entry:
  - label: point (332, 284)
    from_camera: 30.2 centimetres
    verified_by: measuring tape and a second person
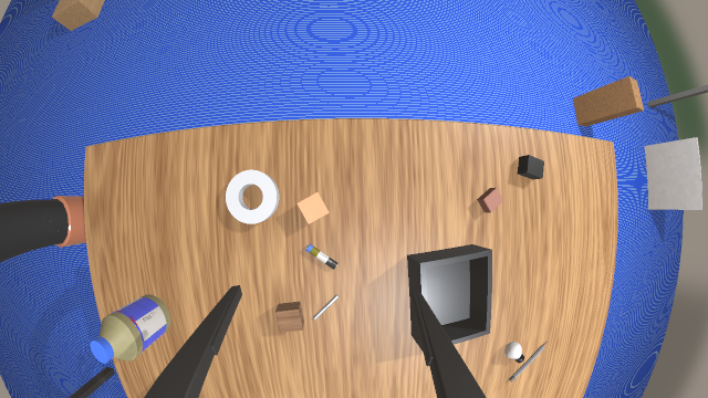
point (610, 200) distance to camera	35.9 centimetres
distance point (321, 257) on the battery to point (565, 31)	212.7 centimetres
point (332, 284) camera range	30.2 centimetres
